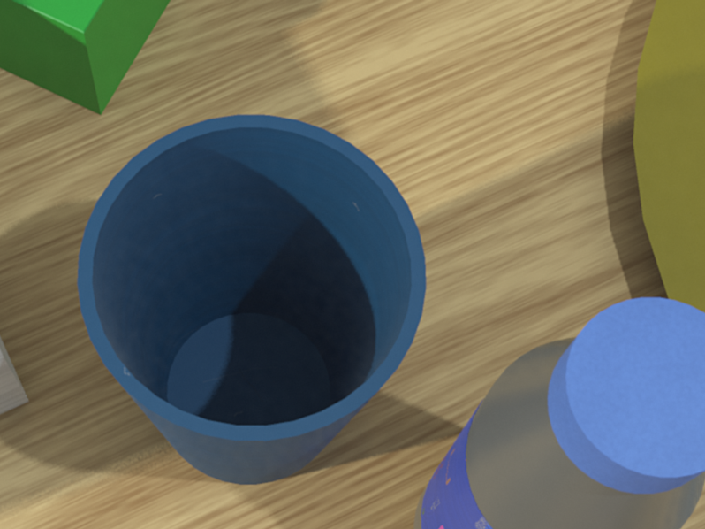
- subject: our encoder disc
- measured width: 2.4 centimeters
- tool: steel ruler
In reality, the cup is 7 centimeters wide.
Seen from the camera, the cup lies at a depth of 34.1 centimeters.
